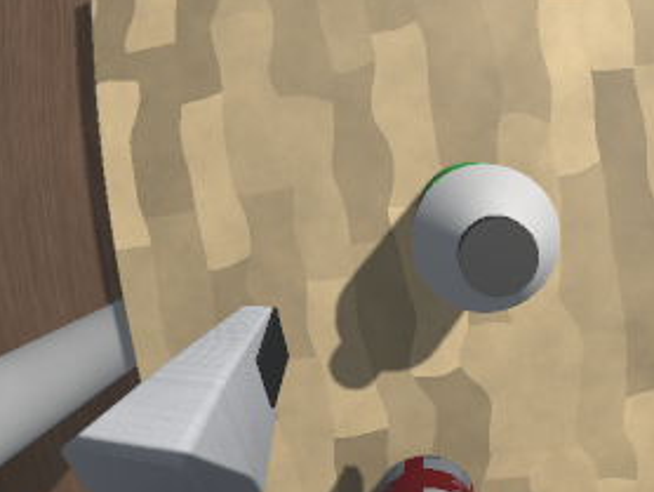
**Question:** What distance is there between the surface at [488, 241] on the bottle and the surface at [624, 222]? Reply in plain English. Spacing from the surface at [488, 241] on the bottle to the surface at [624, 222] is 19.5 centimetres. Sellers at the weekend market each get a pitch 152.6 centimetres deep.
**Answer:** Going straight from the surface at [488, 241] on the bottle to the surface at [624, 222] covers 19.5 centimetres.

